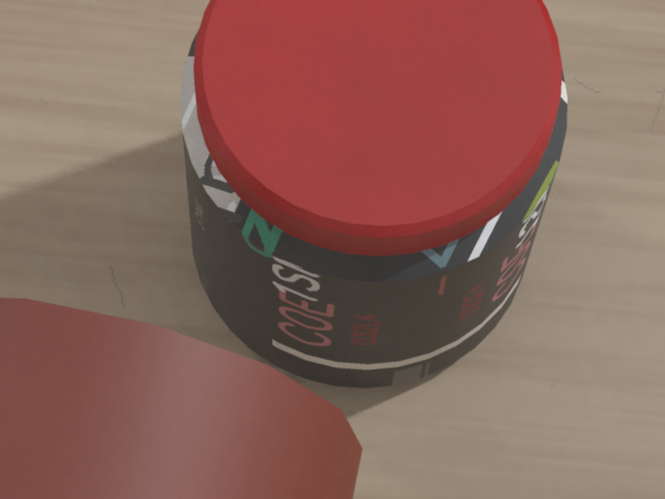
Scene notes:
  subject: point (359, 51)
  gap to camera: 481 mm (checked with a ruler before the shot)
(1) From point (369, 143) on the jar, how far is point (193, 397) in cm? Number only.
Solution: 23.1
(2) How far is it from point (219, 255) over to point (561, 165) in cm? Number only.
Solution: 11.5
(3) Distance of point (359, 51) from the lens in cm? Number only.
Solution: 48.1
